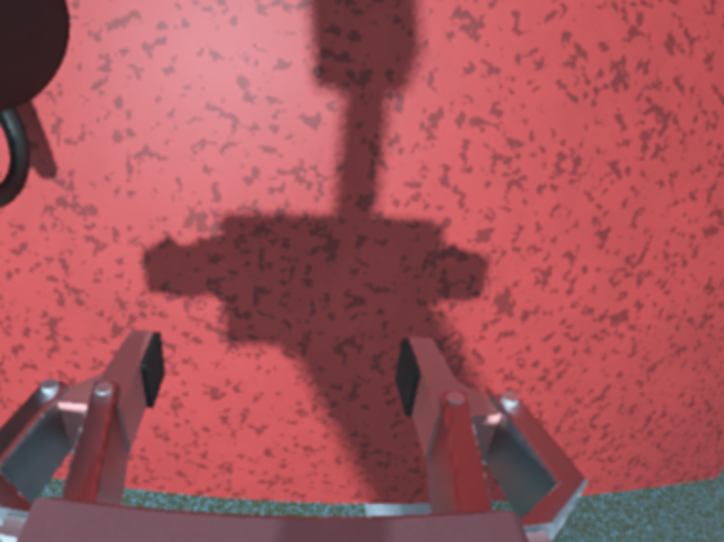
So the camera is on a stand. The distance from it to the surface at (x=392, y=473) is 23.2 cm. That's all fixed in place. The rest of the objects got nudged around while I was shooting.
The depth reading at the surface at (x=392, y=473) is 23.2 cm.
